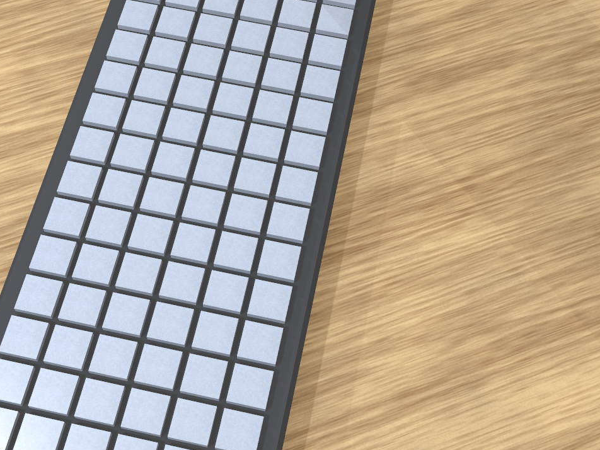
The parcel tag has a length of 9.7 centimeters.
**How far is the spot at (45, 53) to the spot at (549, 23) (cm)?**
about 25.8 centimetres

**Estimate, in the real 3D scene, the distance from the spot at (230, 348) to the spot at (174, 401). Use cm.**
about 3.1 centimetres

